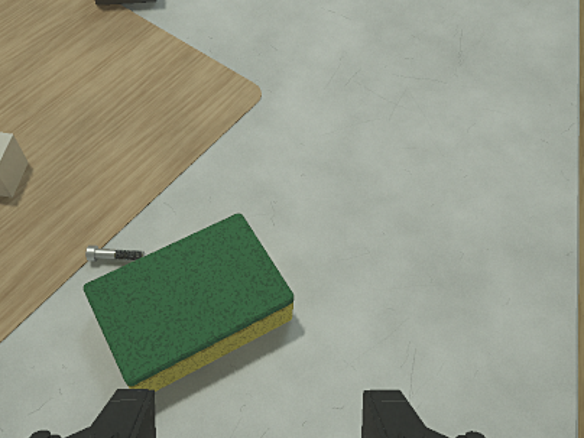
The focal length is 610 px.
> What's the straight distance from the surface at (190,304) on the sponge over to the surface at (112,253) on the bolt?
6.7 centimetres
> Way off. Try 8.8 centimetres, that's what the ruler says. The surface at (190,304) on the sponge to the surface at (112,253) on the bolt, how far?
8.8 centimetres
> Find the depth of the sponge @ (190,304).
40.3 centimetres
